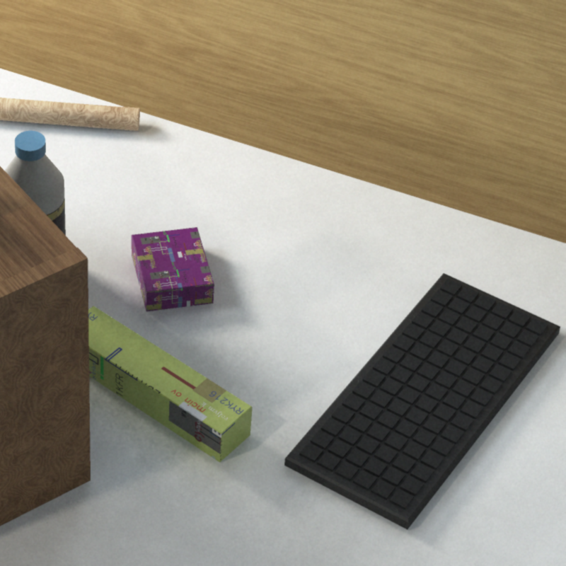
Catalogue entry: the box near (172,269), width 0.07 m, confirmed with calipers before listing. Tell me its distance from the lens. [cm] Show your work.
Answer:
True span ≈ 7.0 cm (your figure)
Edges: (136, 273), (208, 264)
Span in the image = √((208 − 136)² + (273 − 264)²) = 73 px
Focal length ≈ 2000 px
Depth = focal length × true span / span in the image = 2000 × 7.0 / 73 = 191.8 cm
